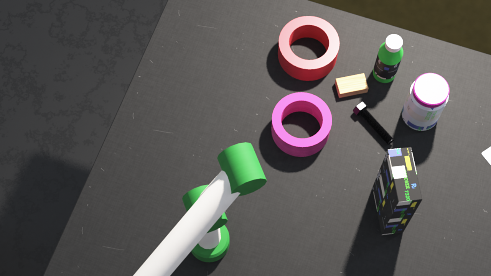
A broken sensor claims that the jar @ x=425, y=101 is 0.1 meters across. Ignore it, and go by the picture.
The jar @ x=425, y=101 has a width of 0.07 meters.
